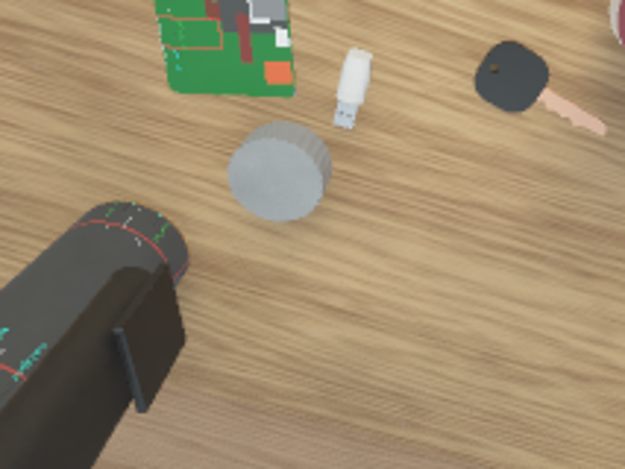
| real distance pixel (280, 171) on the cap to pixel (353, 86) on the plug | 4.9 cm |
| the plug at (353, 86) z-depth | 22.7 cm |
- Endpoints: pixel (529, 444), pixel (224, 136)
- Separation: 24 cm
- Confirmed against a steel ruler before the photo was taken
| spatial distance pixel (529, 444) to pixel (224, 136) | 24 cm |
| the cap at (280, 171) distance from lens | 25.6 cm |
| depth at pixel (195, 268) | 32.2 cm |
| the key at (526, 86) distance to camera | 21.9 cm |
